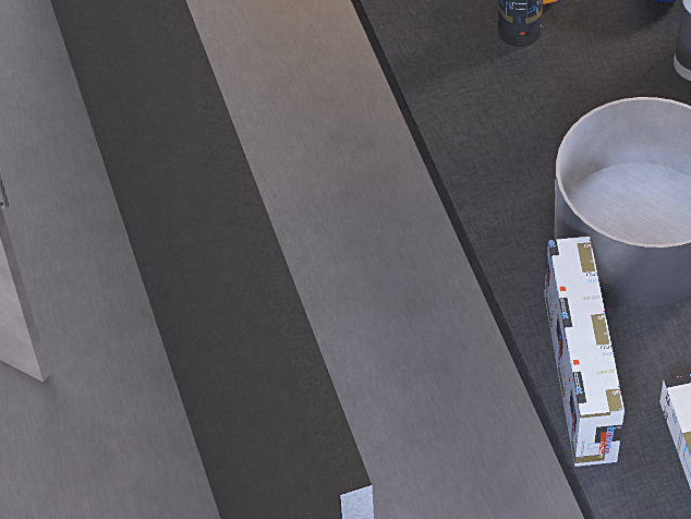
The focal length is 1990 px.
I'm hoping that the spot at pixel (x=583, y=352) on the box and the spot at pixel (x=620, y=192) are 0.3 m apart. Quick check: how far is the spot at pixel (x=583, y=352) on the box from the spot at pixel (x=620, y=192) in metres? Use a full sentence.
Going straight from the spot at pixel (x=583, y=352) on the box to the spot at pixel (x=620, y=192) covers 0.25 m.
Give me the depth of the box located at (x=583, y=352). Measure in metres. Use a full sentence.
The box located at (x=583, y=352) is at a depth of 1.67 m.
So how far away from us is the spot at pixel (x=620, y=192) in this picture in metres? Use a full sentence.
The spot at pixel (x=620, y=192) sits 1.87 m from the camera.
